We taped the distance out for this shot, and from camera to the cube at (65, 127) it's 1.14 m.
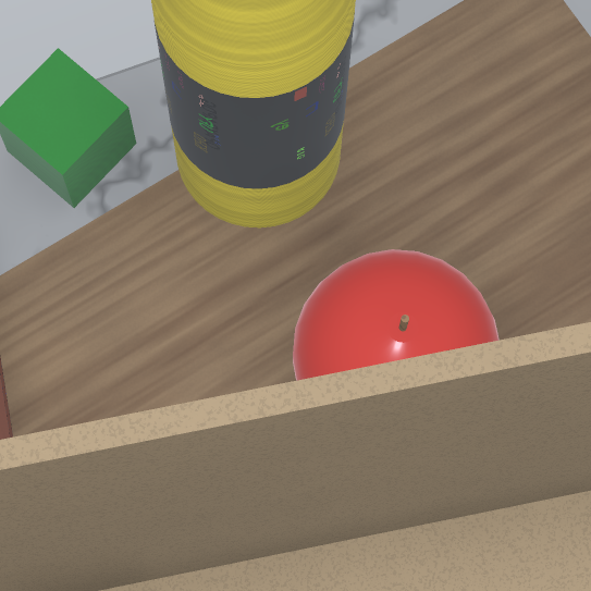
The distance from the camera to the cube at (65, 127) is 1.14 m.
